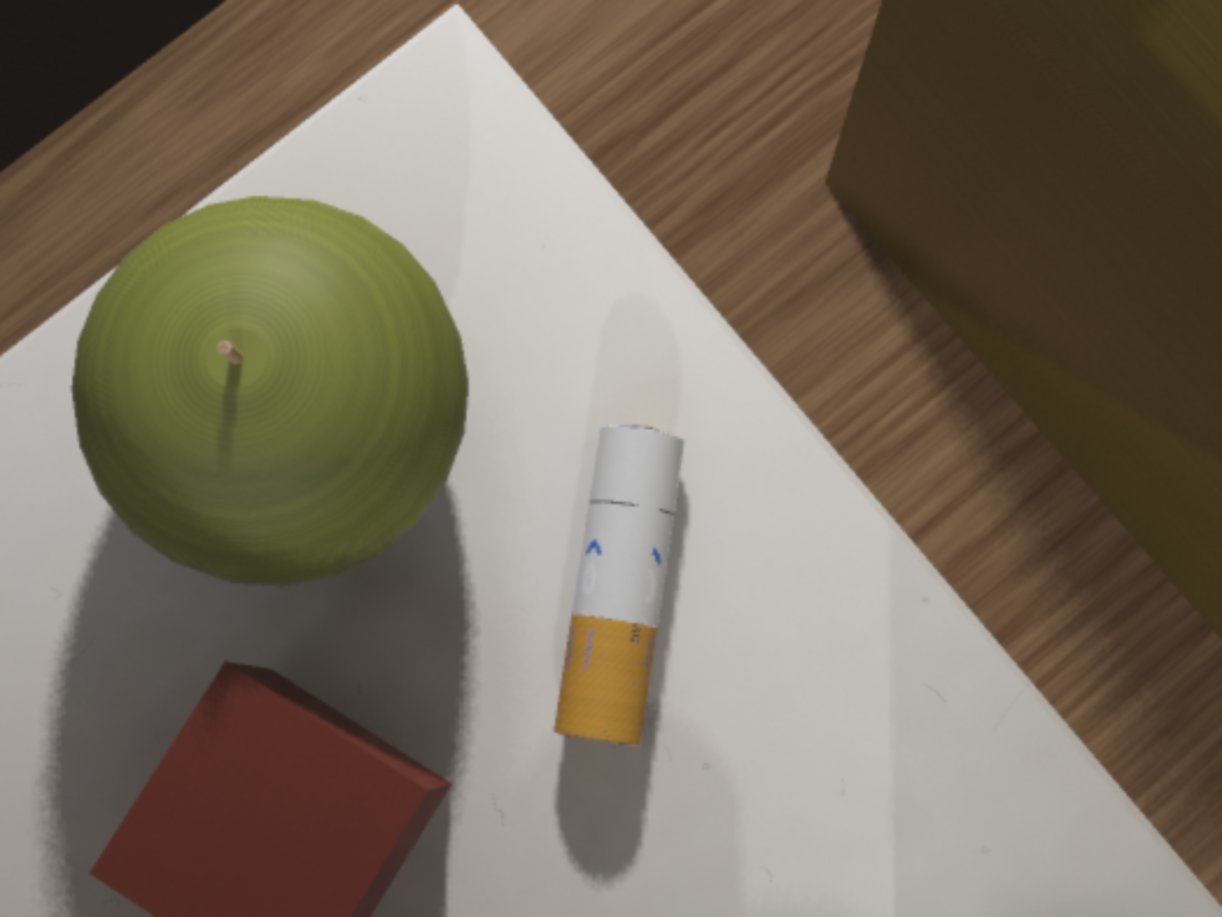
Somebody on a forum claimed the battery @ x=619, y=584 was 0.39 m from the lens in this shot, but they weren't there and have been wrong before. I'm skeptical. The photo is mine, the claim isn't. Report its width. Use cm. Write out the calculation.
Depth ≈ 41.2 cm
Endpoints: (579, 576), (660, 589)
Size in pixels = √((660 - 579)² + (589 - 576)²) = 82 px
Focal length ≈ 1990 px
Real size = depth × size in pixels / focal length = 41.2 × 82 / 1990 = 1.7 cm
